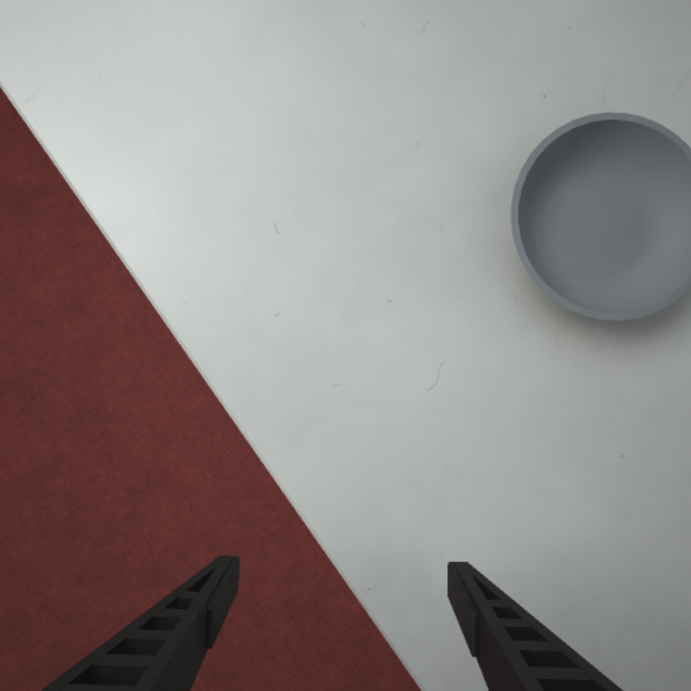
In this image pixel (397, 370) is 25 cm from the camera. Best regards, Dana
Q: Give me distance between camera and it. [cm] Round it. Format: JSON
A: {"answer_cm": 25}
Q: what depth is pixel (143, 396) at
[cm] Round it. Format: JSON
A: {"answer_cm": 127}
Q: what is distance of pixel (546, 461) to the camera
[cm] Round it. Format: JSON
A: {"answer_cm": 25}
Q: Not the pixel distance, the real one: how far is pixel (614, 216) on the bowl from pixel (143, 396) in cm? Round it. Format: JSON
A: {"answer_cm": 127}
